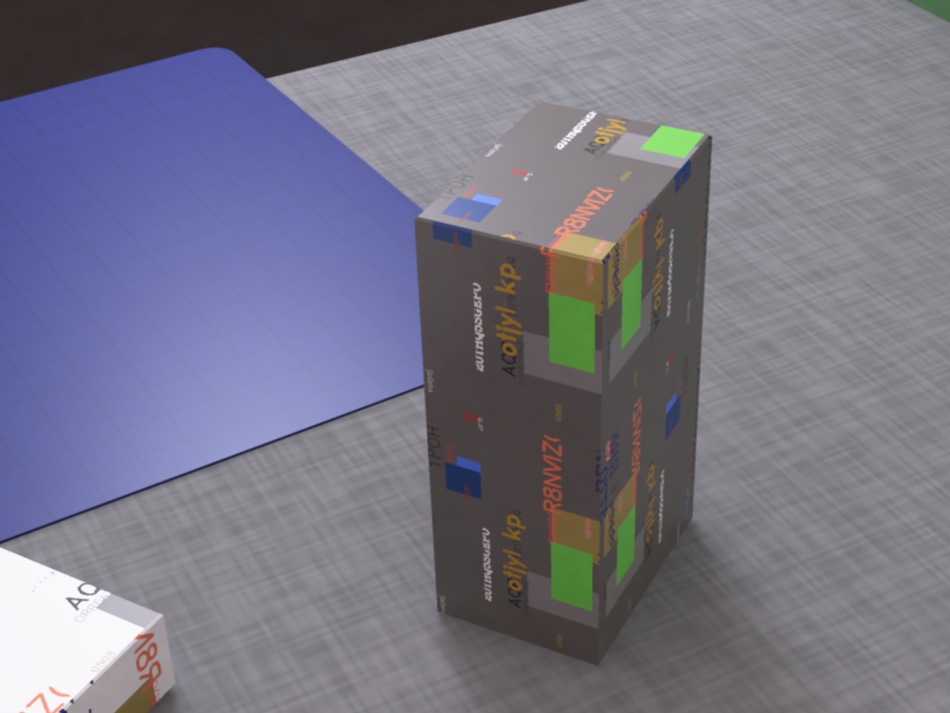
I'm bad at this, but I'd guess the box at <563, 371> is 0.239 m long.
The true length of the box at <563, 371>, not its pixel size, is 0.184 m.
